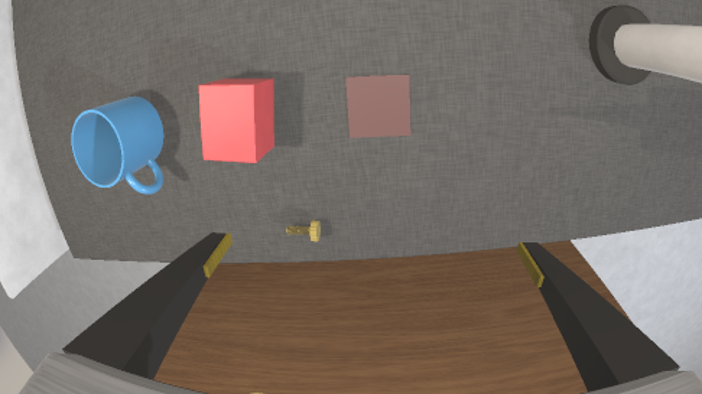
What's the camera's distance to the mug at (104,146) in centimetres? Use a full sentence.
The range from the camera to the mug at (104,146) is 36.8 centimeters.
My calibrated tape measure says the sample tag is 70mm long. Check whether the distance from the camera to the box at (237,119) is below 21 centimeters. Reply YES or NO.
NO
